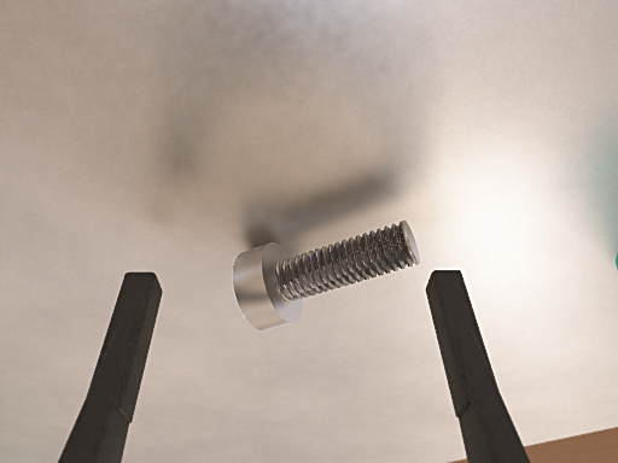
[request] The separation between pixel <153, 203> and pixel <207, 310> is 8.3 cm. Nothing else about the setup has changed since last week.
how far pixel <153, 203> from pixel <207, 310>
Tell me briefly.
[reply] Using the given value, 8.3 cm.
